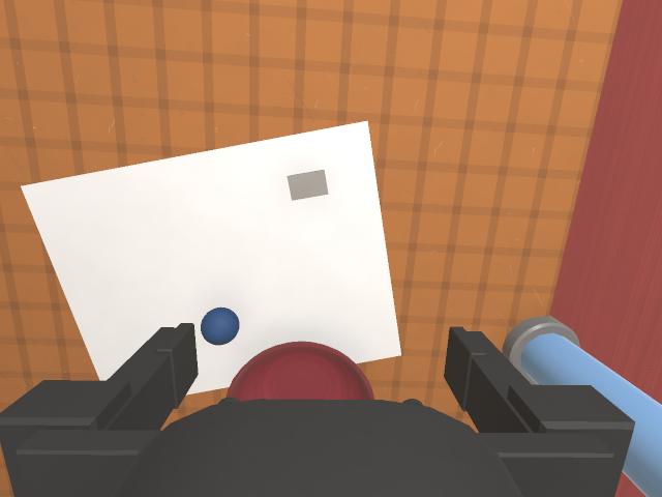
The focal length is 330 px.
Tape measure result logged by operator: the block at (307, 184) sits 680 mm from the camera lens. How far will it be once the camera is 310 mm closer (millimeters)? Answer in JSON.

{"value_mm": 370}

